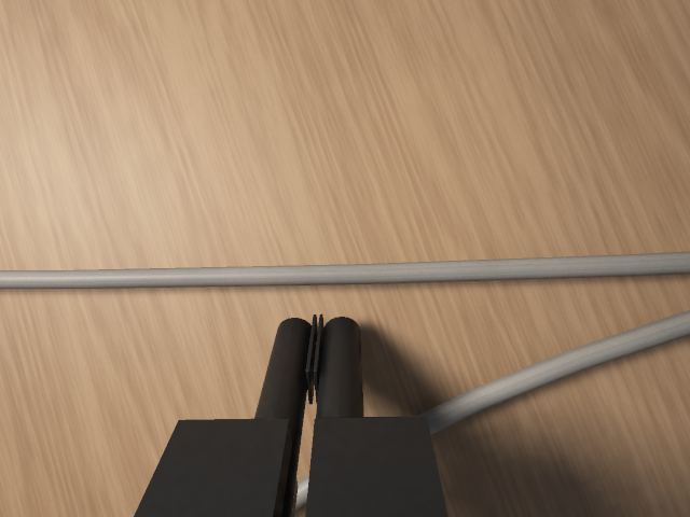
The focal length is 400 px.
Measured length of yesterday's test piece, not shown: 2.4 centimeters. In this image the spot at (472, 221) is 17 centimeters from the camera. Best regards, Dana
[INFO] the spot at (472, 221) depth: 17 centimeters
